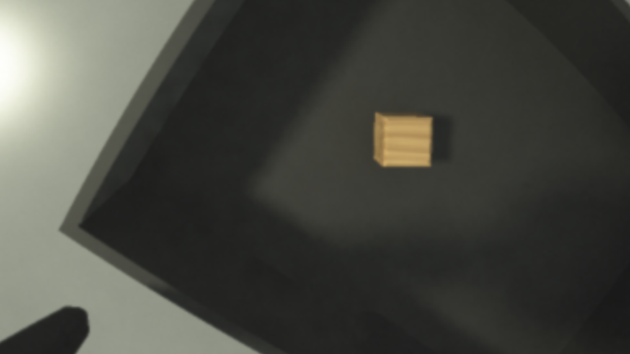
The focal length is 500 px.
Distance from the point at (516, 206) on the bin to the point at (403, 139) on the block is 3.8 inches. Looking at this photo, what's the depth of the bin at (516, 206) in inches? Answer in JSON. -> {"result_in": 11.4}
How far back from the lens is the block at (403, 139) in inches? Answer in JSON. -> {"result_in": 9.7}
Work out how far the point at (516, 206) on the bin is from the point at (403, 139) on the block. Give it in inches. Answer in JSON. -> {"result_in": 3.8}
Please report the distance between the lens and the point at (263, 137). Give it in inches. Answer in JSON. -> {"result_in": 10.4}
